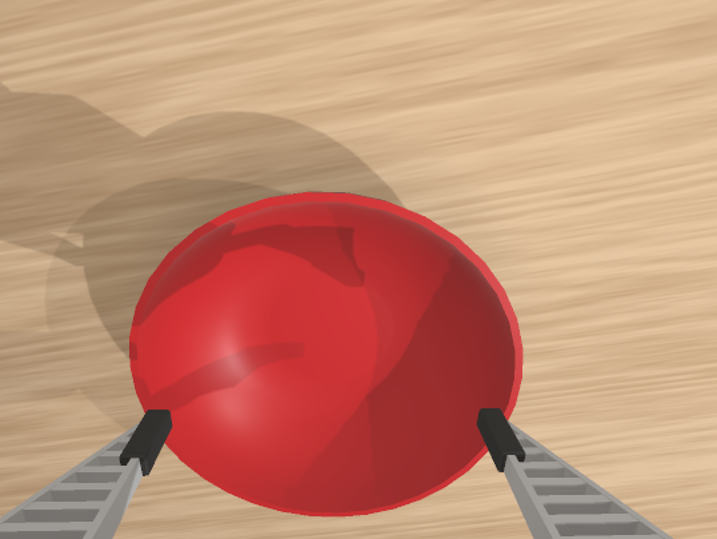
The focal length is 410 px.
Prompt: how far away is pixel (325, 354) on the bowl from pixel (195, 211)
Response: about 0.092 metres

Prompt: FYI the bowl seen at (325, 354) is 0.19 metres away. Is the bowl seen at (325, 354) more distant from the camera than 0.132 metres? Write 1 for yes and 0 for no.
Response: 1

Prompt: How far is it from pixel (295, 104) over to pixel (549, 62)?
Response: about 0.091 metres

